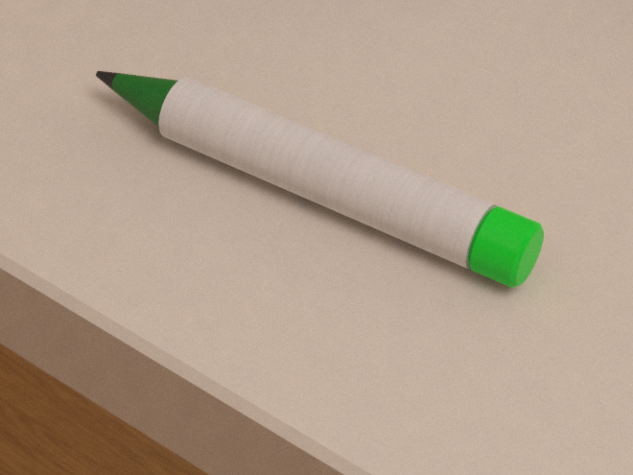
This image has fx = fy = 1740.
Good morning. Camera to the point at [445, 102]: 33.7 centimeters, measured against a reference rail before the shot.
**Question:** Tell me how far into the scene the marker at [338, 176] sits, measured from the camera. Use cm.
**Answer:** 30.4 centimeters

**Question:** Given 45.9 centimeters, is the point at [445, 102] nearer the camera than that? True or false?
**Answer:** True

